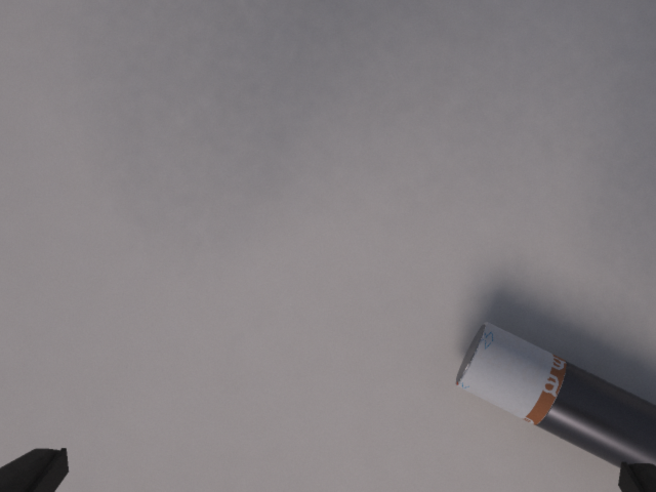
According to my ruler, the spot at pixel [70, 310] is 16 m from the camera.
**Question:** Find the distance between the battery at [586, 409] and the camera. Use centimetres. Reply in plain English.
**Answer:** 13 centimetres or so.

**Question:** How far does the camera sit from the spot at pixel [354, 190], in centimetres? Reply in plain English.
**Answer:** Approximately 15 centimetres.

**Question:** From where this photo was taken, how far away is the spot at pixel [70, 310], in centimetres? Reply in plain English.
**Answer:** About 16.4 centimetres, going by the photo. Is 16 m a typo?

